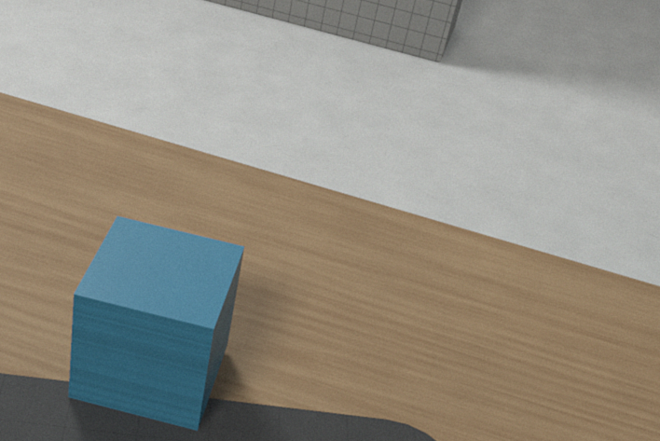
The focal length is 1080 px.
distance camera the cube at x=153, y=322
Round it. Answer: I'd say 24cm.
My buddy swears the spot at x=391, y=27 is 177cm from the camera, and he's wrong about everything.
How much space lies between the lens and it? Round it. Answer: Looks like 193cm.
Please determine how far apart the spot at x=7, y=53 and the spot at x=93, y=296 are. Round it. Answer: Just about 156cm.
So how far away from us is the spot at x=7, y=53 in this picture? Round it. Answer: Roughly 170cm from the viewpoint.
